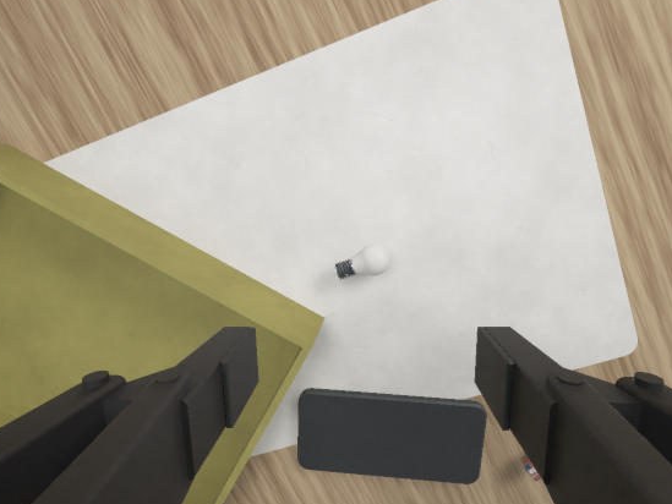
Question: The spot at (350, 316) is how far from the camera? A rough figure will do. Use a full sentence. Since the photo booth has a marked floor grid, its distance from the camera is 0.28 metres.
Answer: In camera coordinates, the spot at (350, 316) has a depth of 0.28 metres.

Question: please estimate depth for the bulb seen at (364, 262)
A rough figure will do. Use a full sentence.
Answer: The range from the camera to the bulb seen at (364, 262) is 0.25 metres.

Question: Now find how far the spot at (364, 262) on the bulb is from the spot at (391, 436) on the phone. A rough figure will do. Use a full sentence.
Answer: As the crow flies, the spot at (391, 436) on the phone to the spot at (364, 262) on the bulb is 0.15 metres.

